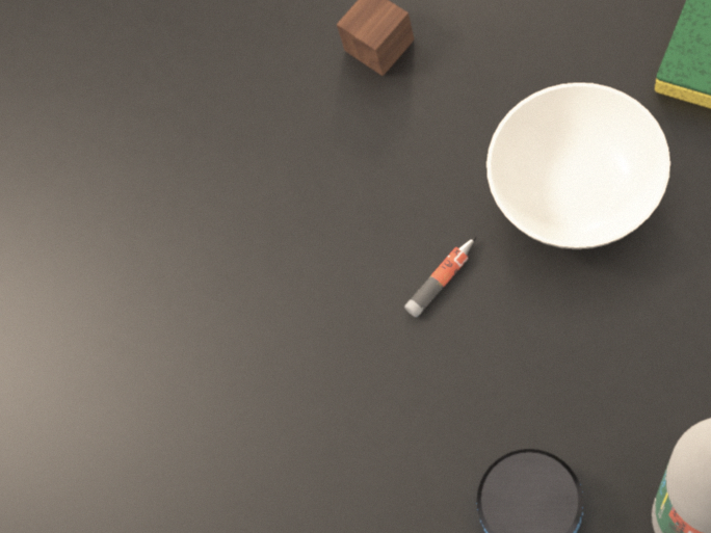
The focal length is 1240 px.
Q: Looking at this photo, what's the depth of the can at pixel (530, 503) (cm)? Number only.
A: 98
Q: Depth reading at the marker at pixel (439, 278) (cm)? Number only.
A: 108
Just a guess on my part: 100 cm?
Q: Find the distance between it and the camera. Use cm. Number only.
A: 108
